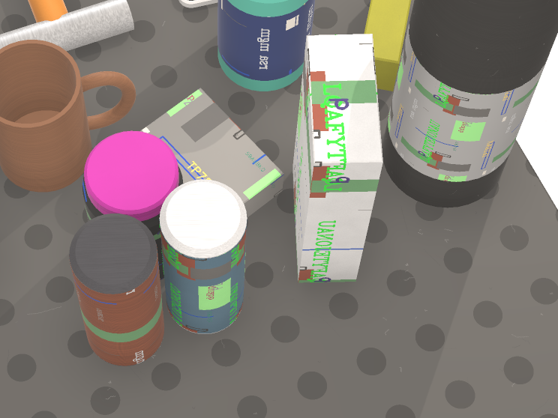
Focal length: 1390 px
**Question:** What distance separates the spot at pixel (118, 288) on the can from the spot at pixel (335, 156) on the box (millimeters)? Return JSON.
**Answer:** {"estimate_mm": 149}

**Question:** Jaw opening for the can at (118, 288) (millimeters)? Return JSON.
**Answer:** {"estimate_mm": 51}

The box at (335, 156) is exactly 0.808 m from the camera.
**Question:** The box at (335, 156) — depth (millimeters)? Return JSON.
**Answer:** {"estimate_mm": 808}

